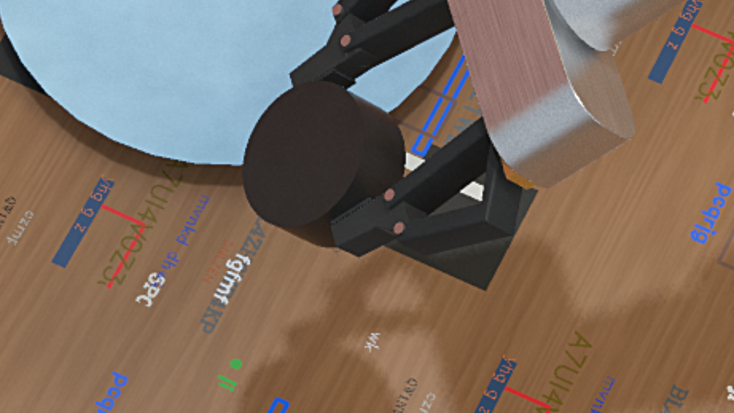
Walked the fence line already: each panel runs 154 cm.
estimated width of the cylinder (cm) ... 6
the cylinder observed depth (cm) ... 141
